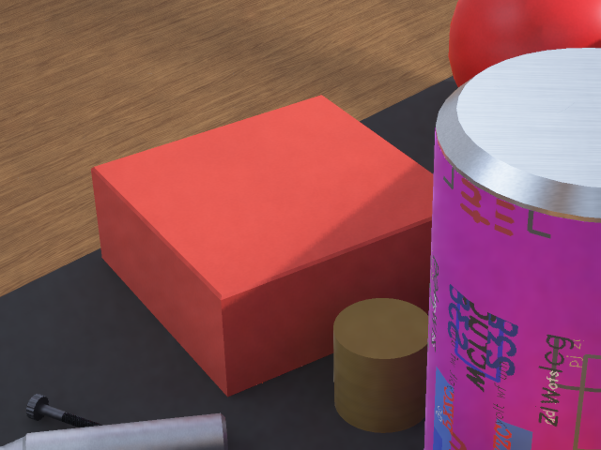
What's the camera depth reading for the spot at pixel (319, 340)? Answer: Looks like 39.4 centimeters.
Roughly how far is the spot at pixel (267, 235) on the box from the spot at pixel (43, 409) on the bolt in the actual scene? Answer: About 7.9 centimeters, straight-line.
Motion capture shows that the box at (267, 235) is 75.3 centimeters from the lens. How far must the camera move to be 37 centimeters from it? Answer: Going by the figure you gave, it's 38.3 centimeters.
